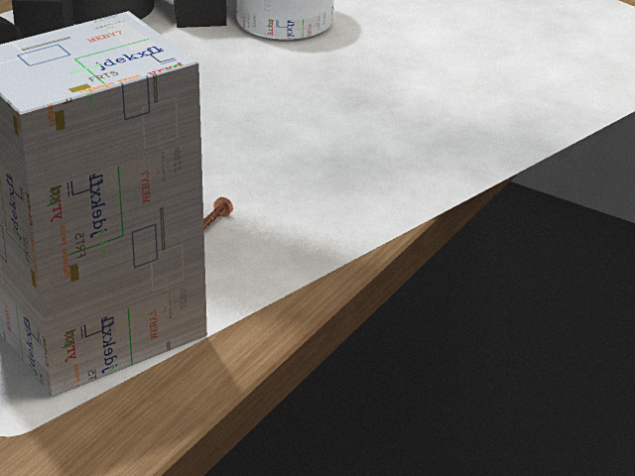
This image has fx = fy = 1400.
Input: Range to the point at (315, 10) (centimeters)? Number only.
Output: 103
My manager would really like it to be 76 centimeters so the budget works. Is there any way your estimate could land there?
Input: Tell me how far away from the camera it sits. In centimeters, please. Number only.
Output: 103
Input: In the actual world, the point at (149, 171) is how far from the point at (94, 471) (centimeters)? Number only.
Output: 14.5
